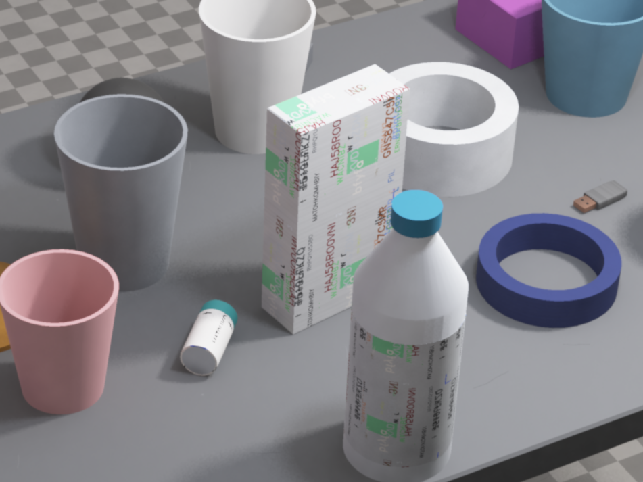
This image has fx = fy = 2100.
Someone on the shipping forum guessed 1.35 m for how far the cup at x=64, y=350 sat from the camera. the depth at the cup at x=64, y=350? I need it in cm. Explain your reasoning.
Real size: about 6.8 cm
Endpoints: (10, 344), (114, 318)
Size in pixels = sqrt((114 - 10)^2 + (344 - 318)^2) = 107 px
Depth = focal length * real size / size in pixels = 2100 * 6.8 / 107 = 133.5 cm
